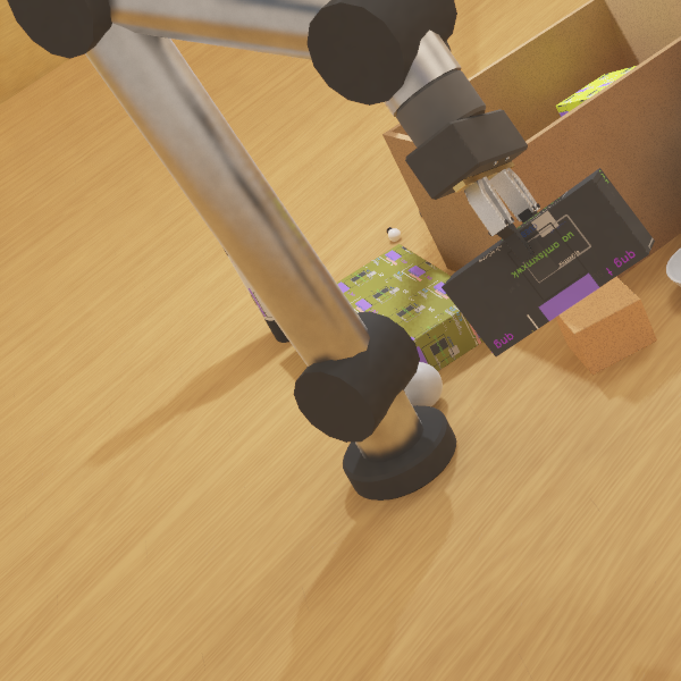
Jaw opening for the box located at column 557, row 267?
approximately 8.5 cm
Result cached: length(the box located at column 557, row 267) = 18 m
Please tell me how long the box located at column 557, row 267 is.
That 18 m doesn't fit this picture. I'd estimate 18 cm.
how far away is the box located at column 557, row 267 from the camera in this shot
approximately 111.2 cm
